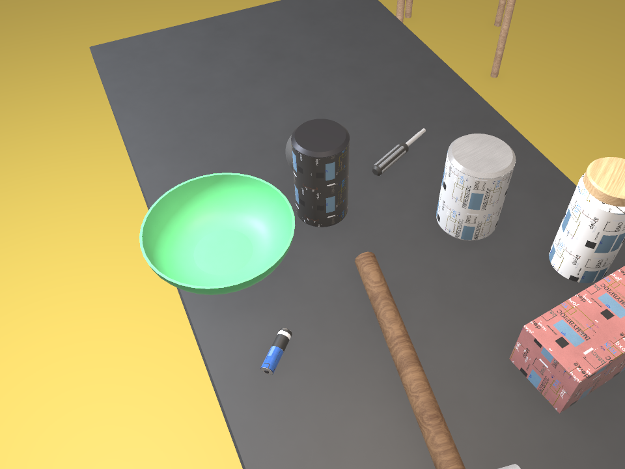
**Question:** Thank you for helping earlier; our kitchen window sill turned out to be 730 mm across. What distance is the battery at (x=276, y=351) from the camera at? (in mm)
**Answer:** 616 millimetres

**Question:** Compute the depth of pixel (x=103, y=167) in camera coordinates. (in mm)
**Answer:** 2027 millimetres

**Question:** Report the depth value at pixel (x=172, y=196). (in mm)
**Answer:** 729 millimetres

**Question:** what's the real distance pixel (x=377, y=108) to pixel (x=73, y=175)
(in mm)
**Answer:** 1423 millimetres

